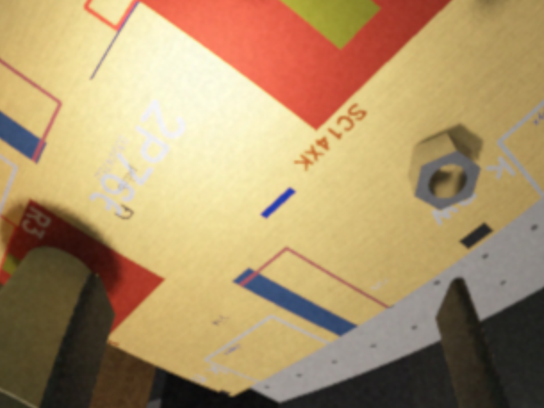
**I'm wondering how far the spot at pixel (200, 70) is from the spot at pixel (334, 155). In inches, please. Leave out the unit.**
3.1

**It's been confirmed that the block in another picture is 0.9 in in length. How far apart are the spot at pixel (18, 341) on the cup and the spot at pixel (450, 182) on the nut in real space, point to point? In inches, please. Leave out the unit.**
9.8

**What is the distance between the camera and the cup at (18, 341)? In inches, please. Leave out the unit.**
8.1

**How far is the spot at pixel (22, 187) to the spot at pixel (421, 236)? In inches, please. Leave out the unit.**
9.7

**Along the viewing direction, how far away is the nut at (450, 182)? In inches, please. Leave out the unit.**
8.4

